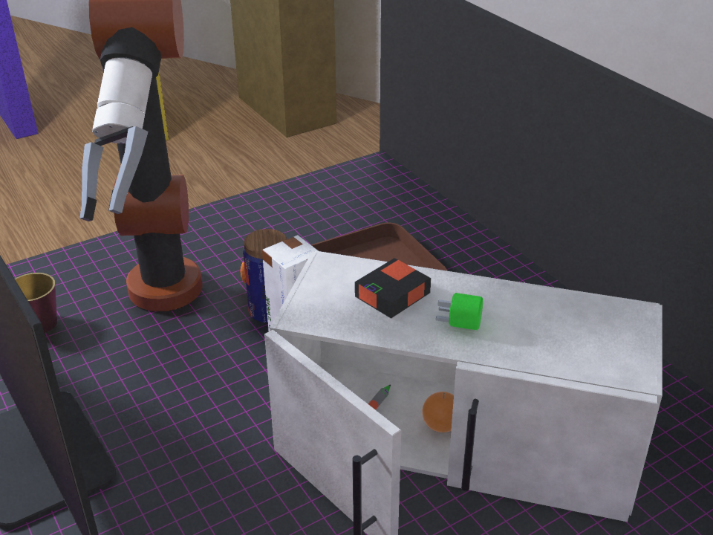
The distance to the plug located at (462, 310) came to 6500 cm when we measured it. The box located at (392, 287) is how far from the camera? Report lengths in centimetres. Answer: 123.2 cm
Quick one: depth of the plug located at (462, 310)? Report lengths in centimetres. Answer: About 117.7 cm, going by the photo. Is 6500 cm a typo?
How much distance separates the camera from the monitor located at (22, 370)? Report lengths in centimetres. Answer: 105.6 cm
